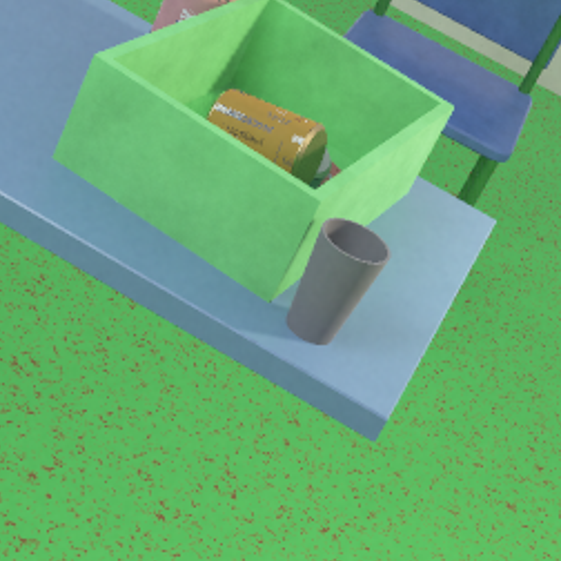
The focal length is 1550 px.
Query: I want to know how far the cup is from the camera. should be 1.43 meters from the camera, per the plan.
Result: 1.4 meters
